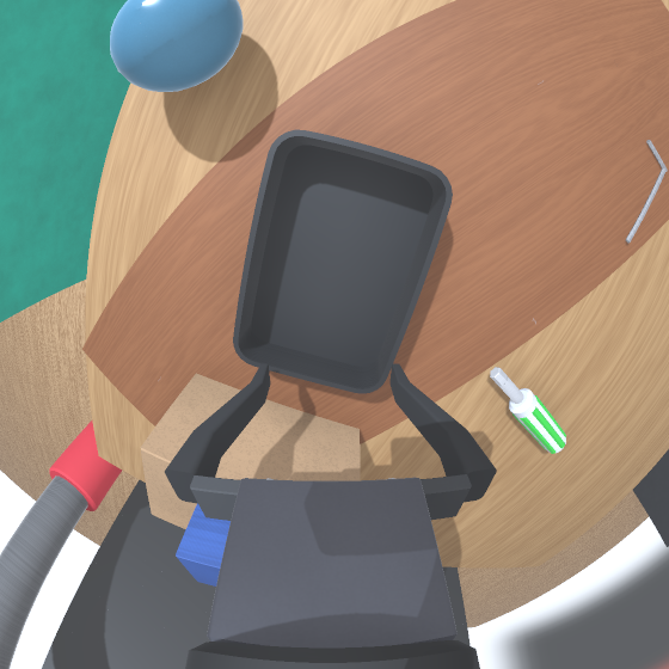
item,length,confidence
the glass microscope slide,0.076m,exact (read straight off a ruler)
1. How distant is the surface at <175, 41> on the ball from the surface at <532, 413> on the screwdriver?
0.283m
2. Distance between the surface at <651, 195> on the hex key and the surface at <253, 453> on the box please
0.319m
